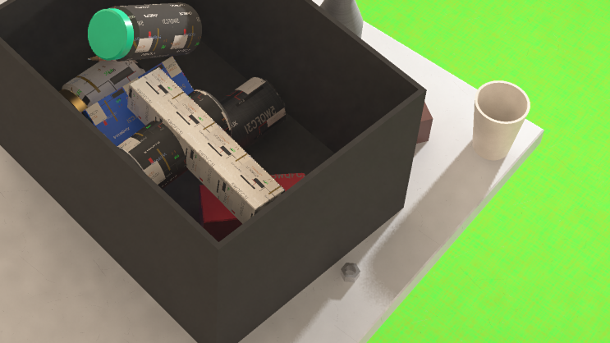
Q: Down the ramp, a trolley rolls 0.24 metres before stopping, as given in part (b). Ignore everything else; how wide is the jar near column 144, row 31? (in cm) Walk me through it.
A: Distance ≈ 152.2 cm
Endpoints: (143, 5), (146, 58)
Size in the image = √((146 − 143)² + (58 − 5)²) = 53 px
Focal length ≈ 1400 px
True size = distance × size in the image ÷ focal length = 152.2 × 53 ÷ 1400 = 5.8 cm
